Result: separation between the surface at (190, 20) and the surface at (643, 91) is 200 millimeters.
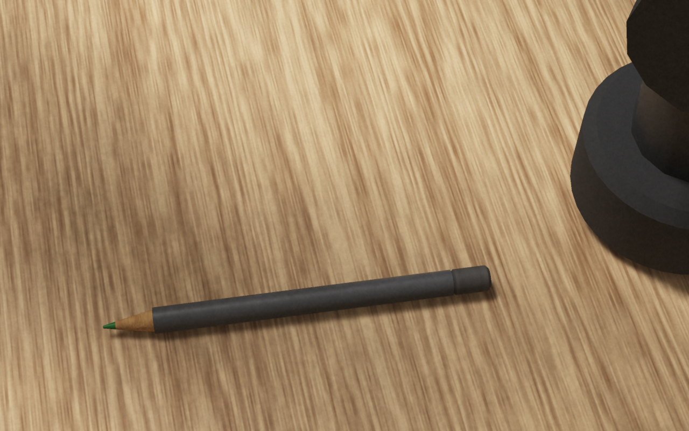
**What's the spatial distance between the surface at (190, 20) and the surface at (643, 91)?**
I get 200 millimeters.

